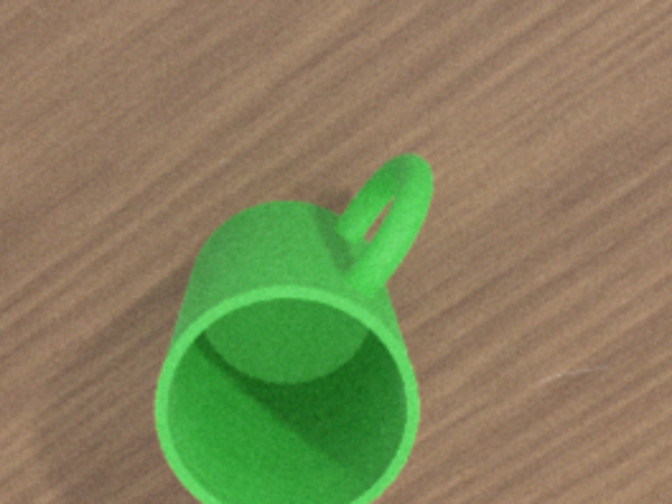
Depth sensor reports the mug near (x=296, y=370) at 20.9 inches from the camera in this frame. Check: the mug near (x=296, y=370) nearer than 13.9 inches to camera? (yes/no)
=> No
